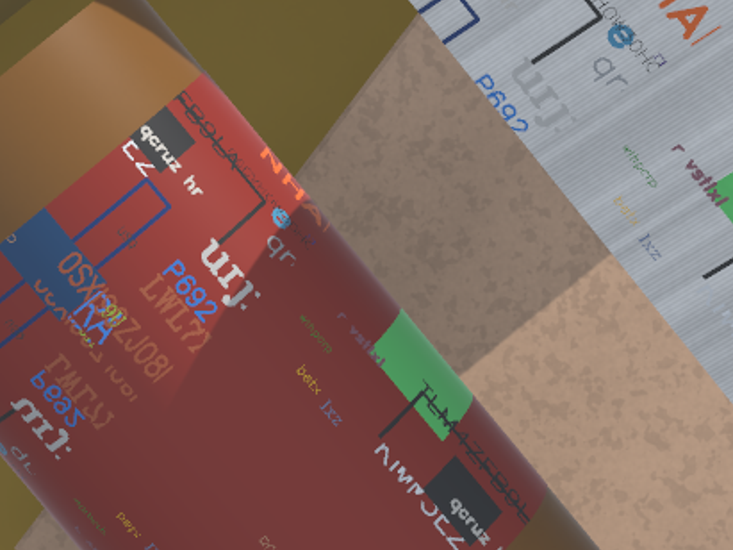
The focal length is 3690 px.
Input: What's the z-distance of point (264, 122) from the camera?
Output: 532 millimeters
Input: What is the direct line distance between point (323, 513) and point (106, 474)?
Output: 26 millimeters
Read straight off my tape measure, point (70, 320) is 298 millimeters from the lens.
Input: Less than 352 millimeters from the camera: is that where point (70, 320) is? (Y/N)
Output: Y
